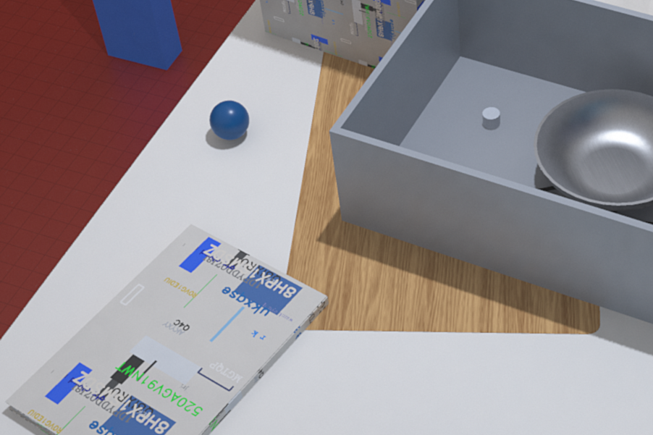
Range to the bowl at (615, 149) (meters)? 1.41 m
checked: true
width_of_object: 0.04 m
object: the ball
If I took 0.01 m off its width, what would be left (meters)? 0.03 m
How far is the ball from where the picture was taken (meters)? 1.49 m
